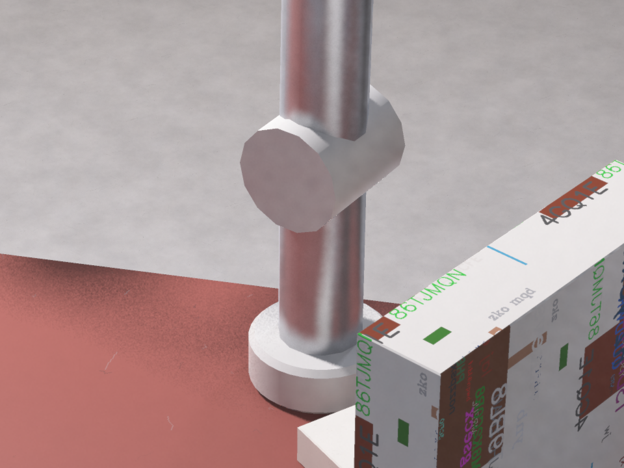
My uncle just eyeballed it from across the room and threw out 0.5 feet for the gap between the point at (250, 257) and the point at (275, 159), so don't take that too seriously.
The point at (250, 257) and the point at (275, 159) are 6.3 feet apart.
